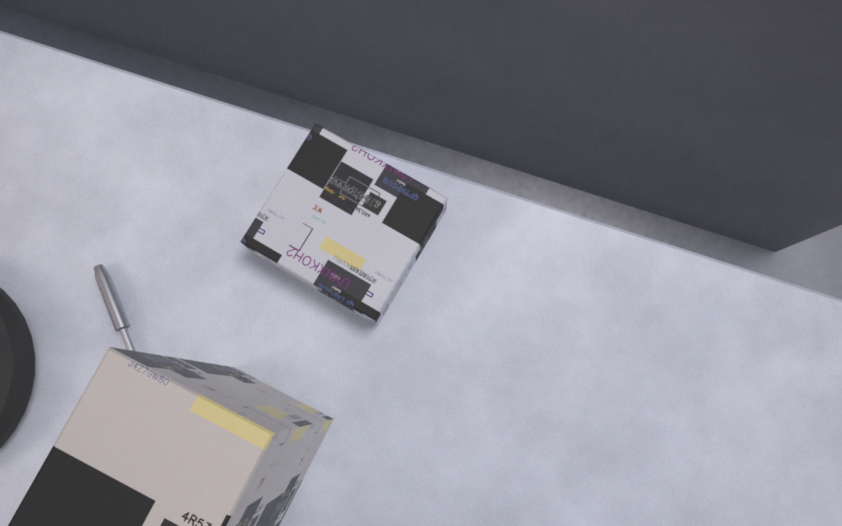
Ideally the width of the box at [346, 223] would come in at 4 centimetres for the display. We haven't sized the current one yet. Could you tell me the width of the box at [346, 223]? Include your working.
Depth ≈ 39.6 cm
Edge pixels: (277, 182), (414, 262)
Apparent size = √((414 - 277)² + (262 - 182)²) = 159 px
Focal length ≈ 780 px
Real size = depth × apparent size / focal length = 39.6 × 159 / 780 = 8.1 cm
